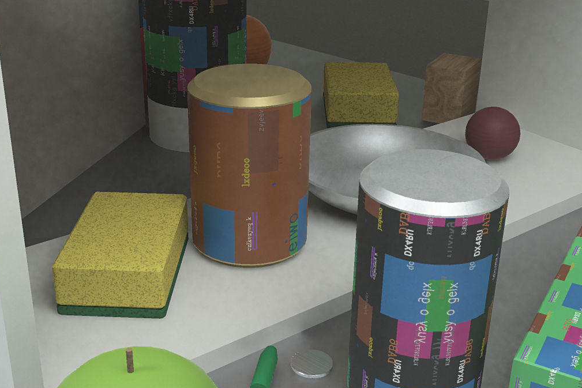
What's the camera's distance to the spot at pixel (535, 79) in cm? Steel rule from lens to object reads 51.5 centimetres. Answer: 51.5 centimetres.
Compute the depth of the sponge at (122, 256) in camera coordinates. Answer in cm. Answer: About 32.7 centimetres.
